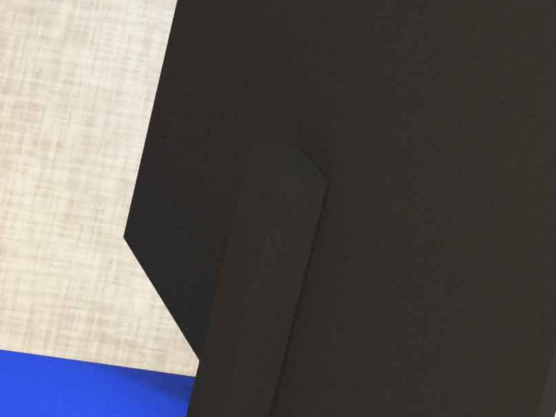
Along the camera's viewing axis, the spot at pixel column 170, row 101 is 1.47 m out.
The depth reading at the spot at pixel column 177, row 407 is 1.61 m.
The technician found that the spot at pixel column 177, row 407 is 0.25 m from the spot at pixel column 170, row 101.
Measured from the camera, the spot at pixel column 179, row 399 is 1.64 m away.
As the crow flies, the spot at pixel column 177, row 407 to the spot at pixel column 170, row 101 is 0.25 m.
